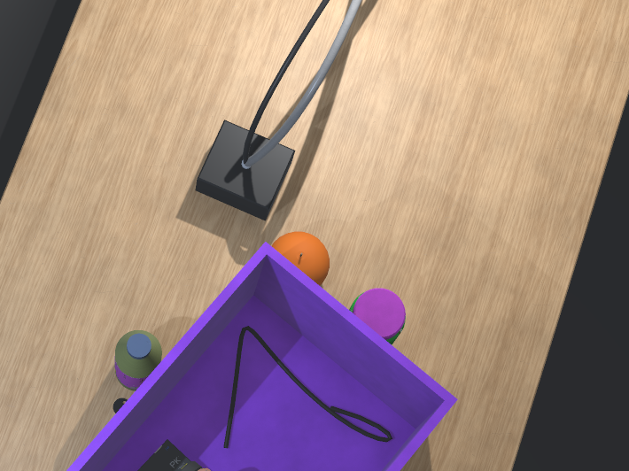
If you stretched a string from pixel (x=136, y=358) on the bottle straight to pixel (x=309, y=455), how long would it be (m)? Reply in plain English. My estimate is 0.29 metres.
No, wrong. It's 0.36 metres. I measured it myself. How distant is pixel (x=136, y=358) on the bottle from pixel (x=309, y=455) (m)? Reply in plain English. Straight line: 0.36 metres.
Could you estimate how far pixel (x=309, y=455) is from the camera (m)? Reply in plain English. The depth is 2.97 metres.
